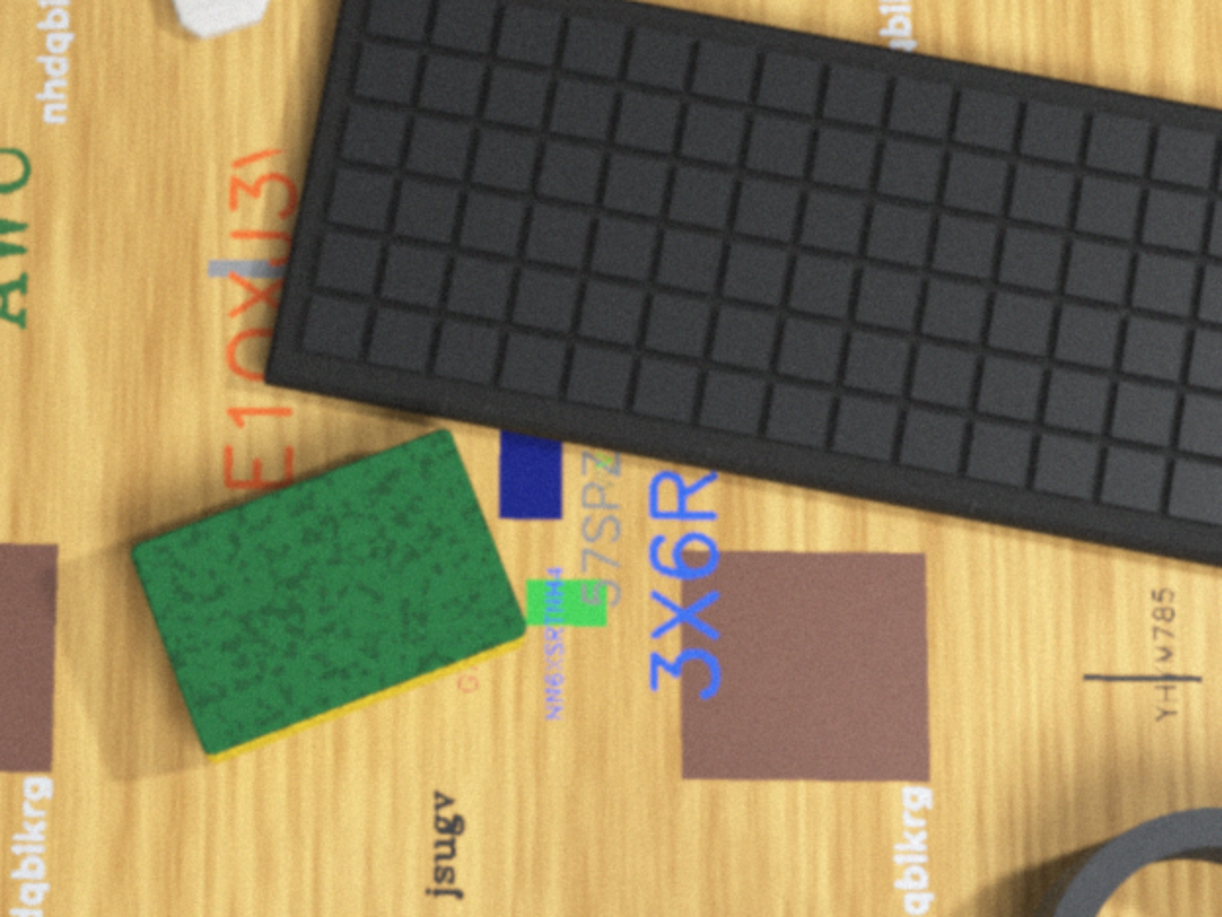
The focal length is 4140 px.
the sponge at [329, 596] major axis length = 9.5 centimeters
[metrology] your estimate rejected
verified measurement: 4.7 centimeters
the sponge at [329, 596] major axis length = 4.7 centimeters
